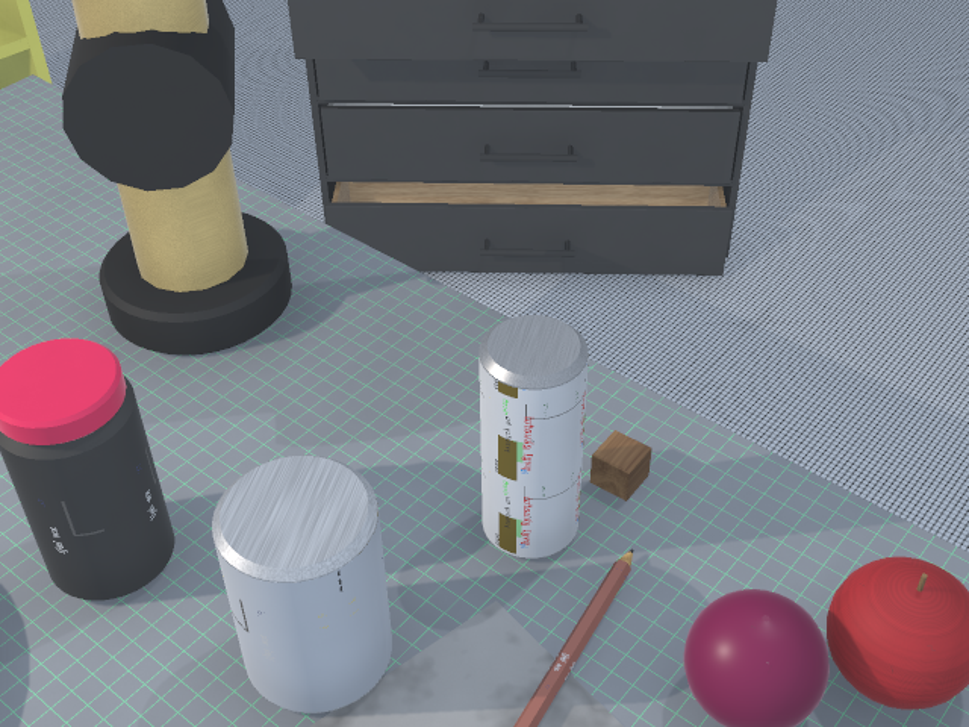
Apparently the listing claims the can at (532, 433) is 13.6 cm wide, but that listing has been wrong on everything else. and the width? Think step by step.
Distance ≈ 61.3 cm
Endpoints: (480, 436), (583, 436)
Size in pixels = 583 - 480 = 103 px
Focal length ≈ 1220 px
Real size = distance * size in pixels / focal length = 61.3 * 103 / 1220 = 5.2 cm
